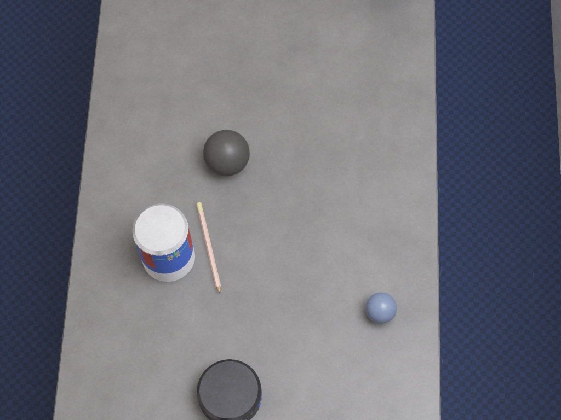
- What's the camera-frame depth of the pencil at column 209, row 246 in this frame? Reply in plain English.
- It's about 171 centimeters away.
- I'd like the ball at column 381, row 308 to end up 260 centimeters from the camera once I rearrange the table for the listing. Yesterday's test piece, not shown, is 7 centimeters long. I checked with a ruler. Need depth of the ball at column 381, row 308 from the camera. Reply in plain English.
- Depth: 163 centimeters.
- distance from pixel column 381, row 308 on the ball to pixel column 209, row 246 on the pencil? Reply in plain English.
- I get 26 centimeters.
